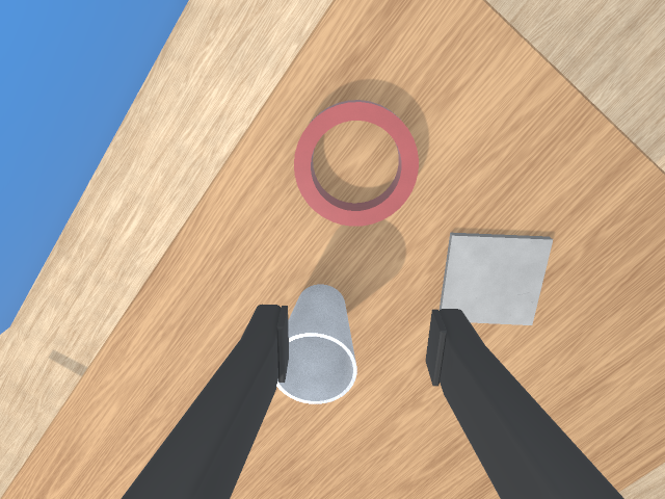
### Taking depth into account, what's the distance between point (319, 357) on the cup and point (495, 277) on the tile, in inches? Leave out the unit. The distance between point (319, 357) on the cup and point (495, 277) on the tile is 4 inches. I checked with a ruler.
4

